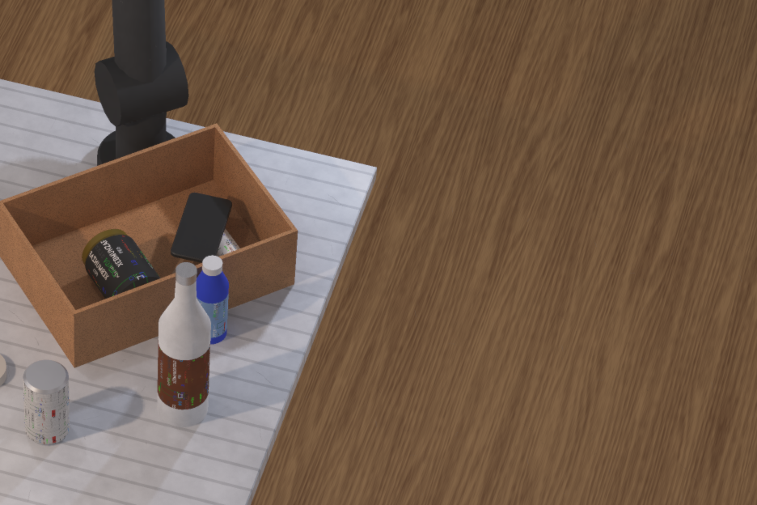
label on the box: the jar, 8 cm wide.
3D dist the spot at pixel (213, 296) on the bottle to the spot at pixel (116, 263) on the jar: 16 cm
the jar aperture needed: 8 cm
